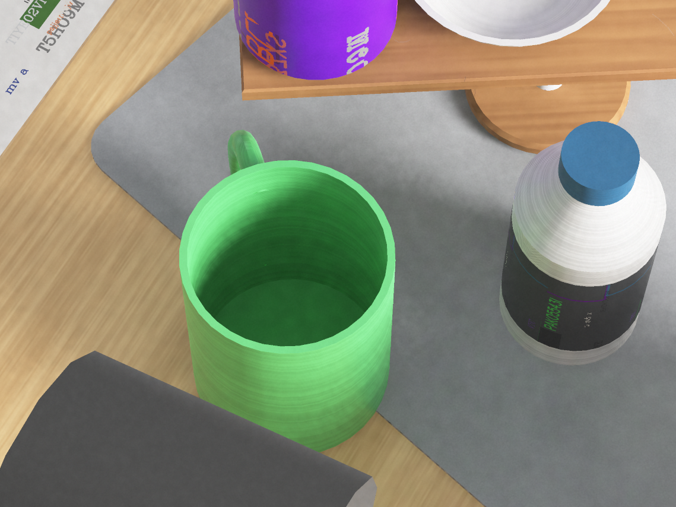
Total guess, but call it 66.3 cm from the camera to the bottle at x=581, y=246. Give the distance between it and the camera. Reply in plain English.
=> 88.9 cm from the camera.
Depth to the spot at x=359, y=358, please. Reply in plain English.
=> 89.4 cm from the camera.
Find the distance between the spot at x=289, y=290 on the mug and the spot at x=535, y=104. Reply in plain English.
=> roughly 14.1 cm
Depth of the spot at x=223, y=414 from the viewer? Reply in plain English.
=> Maybe 55.1 cm.
